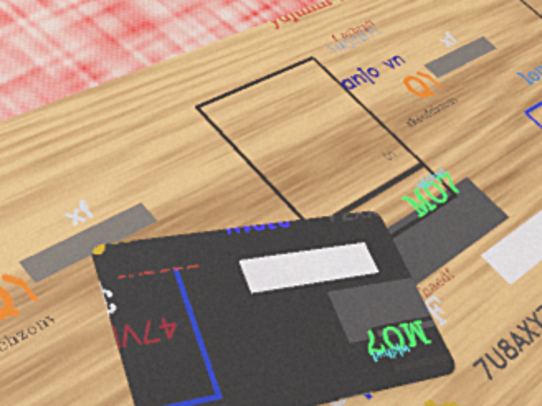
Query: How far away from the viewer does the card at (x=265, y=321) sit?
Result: About 21 centimetres.
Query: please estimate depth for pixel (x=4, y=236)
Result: About 21 centimetres.
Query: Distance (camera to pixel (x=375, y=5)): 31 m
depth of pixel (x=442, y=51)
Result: About 31 centimetres.
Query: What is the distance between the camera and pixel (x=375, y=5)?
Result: Roughly 31 centimetres. The 31 m figure must have the wrong number or unit.
